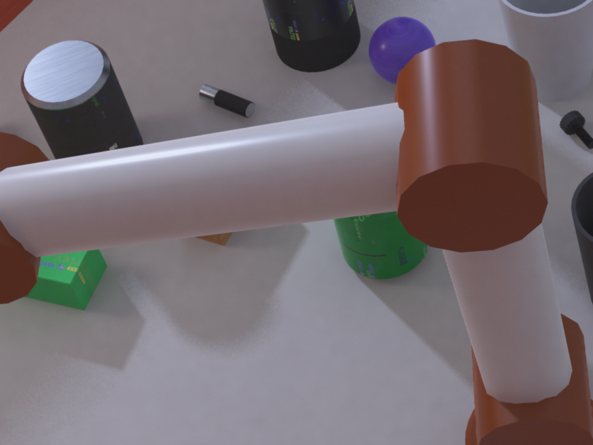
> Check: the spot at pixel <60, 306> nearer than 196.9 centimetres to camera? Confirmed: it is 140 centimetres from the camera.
yep
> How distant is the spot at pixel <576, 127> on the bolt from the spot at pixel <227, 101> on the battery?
Straight line: 36.3 centimetres.
